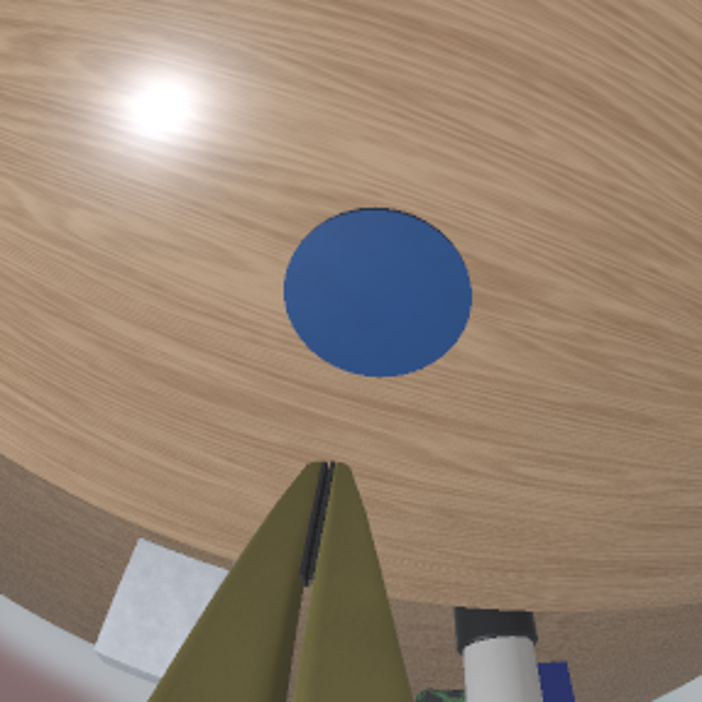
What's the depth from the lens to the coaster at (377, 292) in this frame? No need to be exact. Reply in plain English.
Along the camera's viewing axis, the coaster at (377, 292) is 22 centimetres out.

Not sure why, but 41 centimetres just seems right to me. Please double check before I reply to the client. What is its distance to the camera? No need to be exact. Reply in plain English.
The coaster at (377, 292) is at a depth of 22 centimetres.

